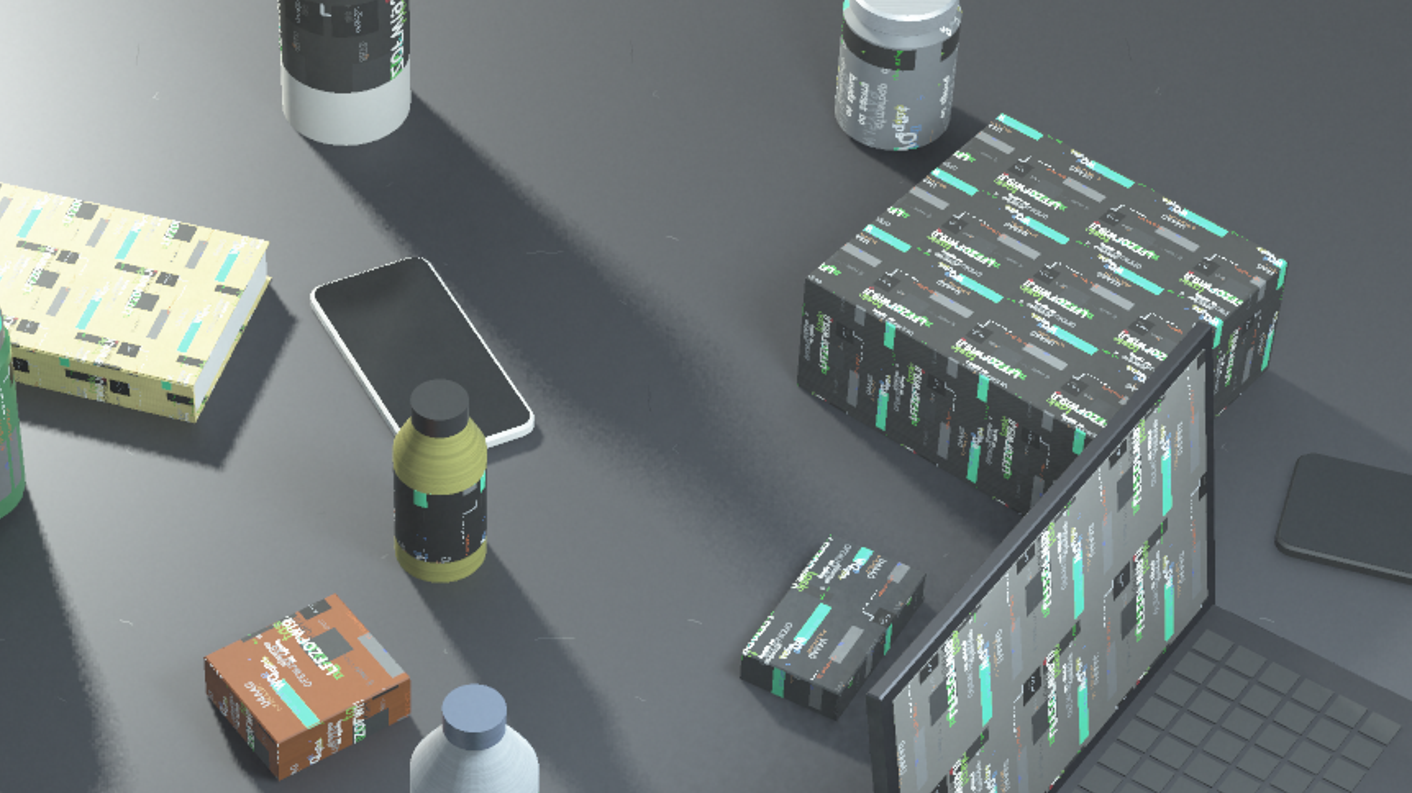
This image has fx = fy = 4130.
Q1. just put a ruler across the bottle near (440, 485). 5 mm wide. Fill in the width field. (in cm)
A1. That 5 mm doesn't fit this picture. I'd estimate 5 centimeters.

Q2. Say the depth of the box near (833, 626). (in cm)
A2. roughly 212 centimeters

